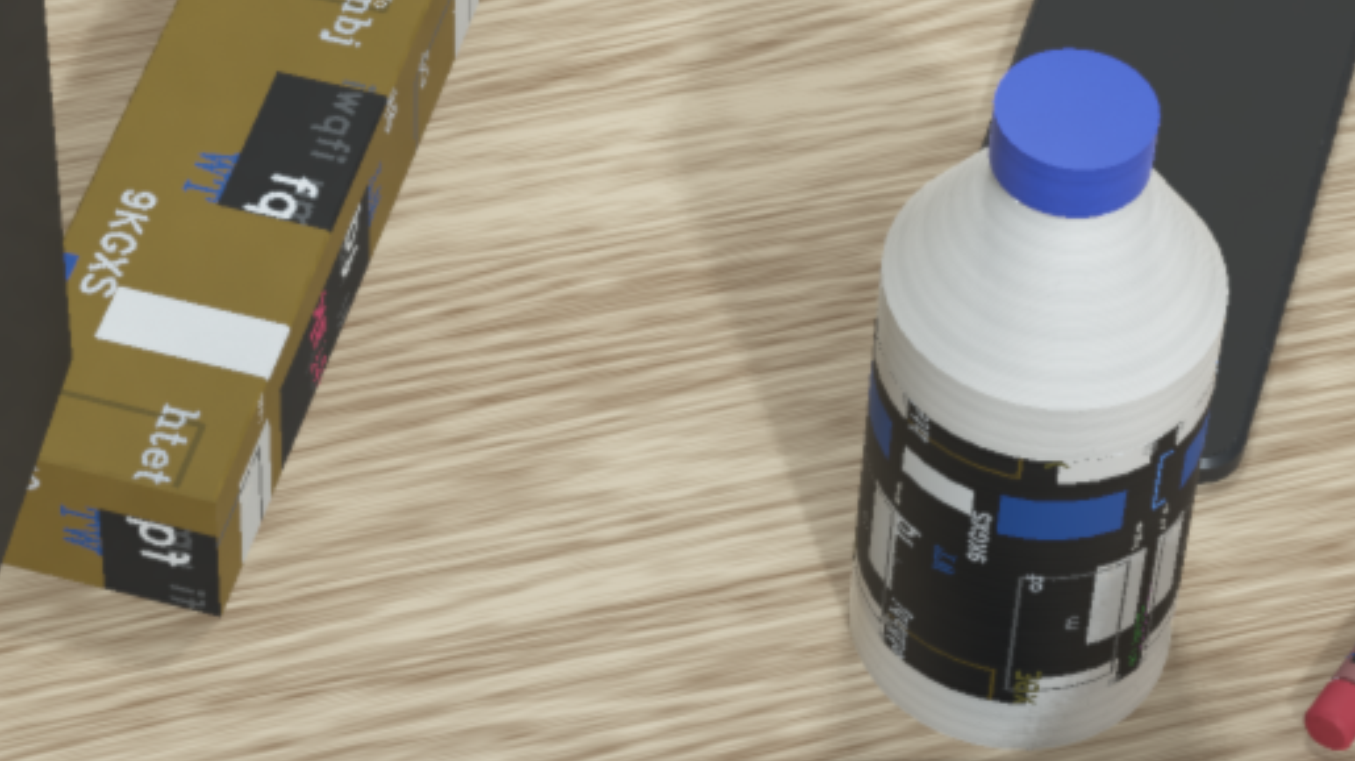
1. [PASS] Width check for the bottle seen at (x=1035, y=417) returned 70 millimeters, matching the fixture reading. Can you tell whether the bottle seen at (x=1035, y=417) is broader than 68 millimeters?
yes
